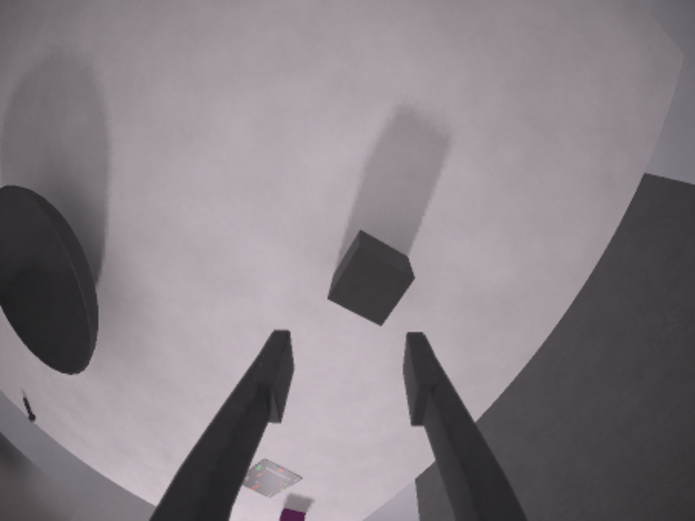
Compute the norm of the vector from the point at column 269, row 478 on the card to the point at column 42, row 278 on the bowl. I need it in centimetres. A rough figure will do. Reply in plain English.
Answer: 35 cm
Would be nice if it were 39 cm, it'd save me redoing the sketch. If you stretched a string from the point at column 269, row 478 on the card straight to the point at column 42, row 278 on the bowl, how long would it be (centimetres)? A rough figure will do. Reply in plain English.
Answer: I'd say 35 cm.
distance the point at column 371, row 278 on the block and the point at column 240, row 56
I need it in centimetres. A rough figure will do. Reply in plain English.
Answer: Estimated: 17 cm.
